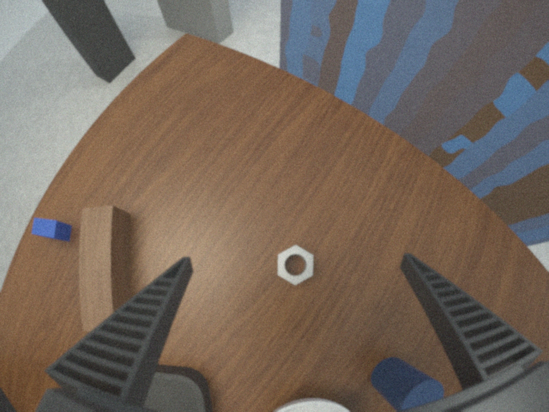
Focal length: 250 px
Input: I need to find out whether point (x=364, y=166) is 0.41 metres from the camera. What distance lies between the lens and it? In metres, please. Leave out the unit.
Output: 0.27
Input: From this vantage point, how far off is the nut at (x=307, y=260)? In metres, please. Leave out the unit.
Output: 0.23
